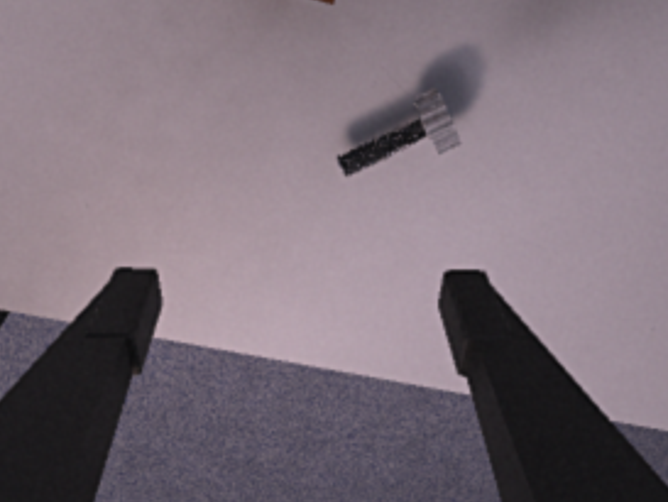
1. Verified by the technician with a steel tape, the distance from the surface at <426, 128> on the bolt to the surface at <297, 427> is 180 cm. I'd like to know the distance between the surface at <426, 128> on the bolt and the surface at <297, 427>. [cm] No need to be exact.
180 cm
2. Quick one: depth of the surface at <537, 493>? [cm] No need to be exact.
Around 11 cm
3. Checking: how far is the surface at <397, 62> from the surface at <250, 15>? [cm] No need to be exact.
Around 6 cm
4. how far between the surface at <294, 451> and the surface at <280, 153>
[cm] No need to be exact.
Around 187 cm
